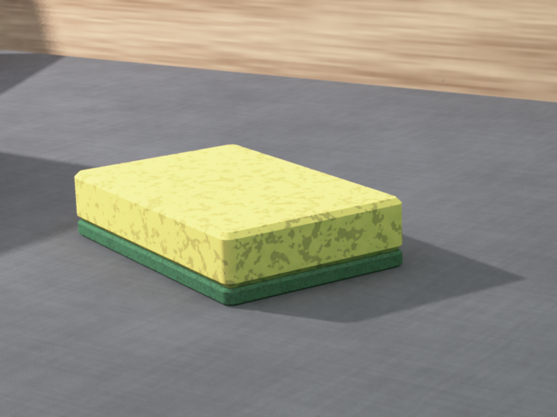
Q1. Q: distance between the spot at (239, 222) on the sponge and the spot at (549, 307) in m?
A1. ~0.105 metres.

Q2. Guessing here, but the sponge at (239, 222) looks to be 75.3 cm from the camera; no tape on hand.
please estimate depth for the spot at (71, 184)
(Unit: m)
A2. ~0.678 metres.

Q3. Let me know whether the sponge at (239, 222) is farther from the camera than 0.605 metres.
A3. No.

